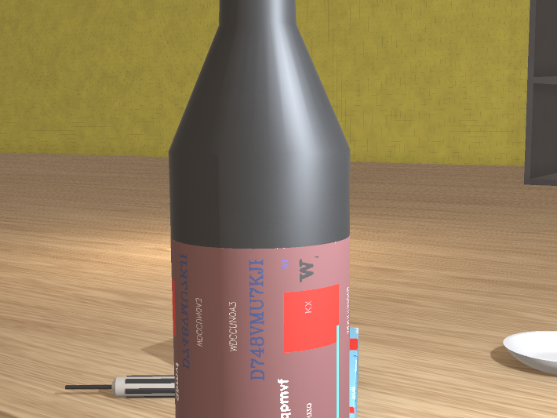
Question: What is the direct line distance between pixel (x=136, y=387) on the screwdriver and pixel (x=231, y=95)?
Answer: 12.8 inches

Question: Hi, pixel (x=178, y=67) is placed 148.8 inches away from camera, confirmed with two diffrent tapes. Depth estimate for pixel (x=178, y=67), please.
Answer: 148.8 inches

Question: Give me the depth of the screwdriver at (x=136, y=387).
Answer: 23.4 inches

